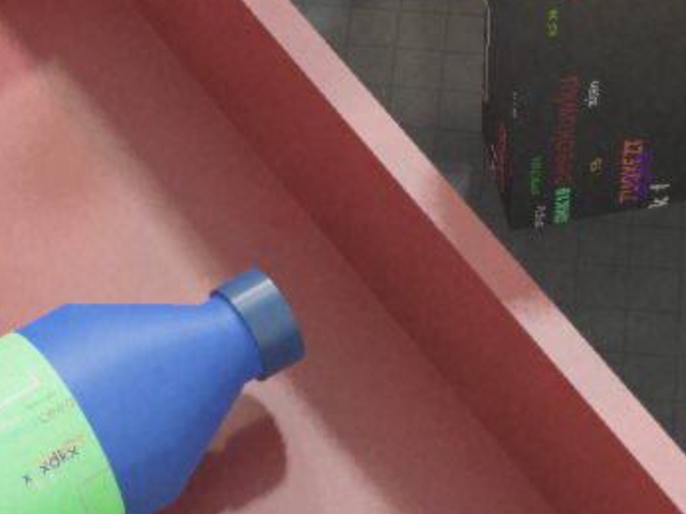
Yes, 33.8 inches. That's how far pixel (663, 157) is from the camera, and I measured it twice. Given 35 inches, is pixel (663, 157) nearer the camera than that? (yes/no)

yes

